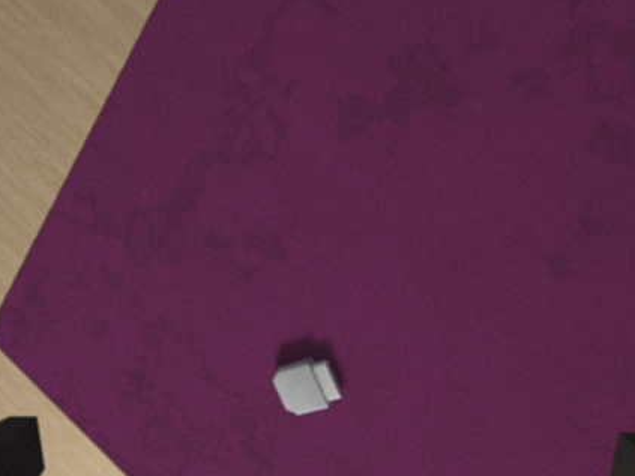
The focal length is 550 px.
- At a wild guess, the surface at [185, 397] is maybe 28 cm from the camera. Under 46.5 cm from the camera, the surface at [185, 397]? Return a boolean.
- True
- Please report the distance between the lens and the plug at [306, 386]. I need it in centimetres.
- About 29.7 cm from the camera.
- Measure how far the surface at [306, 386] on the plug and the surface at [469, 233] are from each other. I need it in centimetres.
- Approximately 12.1 cm.
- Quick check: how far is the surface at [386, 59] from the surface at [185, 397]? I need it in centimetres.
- roughly 23 cm
